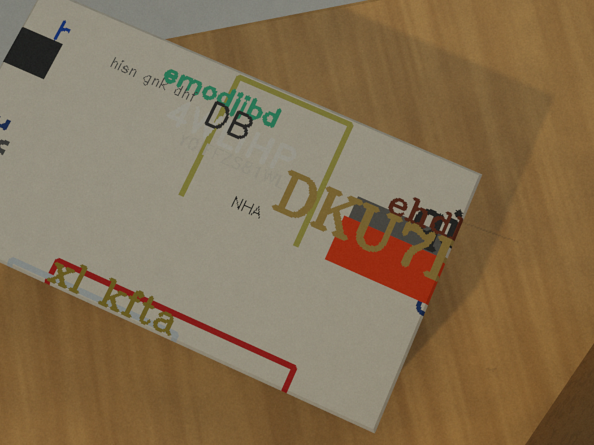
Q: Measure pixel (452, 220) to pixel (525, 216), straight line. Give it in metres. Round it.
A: 0.08
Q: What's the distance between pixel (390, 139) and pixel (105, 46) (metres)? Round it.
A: 0.08
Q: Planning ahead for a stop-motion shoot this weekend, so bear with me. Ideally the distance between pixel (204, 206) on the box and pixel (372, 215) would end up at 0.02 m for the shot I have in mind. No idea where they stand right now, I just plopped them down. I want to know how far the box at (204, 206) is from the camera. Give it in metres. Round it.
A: 0.21
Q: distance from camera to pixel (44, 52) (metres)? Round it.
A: 0.22
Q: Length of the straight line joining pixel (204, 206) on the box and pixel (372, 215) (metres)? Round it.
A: 0.04
